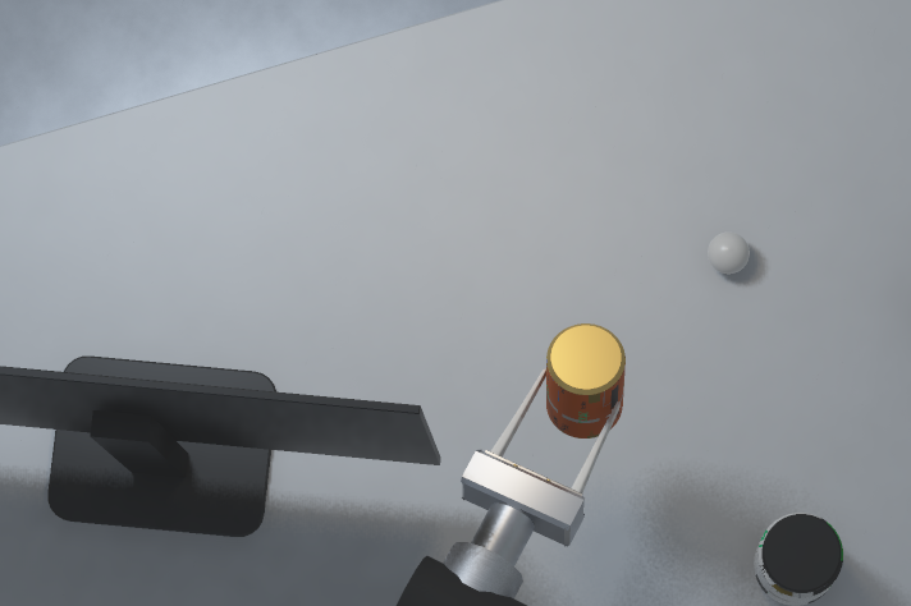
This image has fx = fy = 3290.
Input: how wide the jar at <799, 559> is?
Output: 8 centimetres wide.
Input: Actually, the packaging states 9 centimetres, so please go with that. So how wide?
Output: 9 centimetres
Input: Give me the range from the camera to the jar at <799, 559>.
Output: Depth: 351 centimetres.
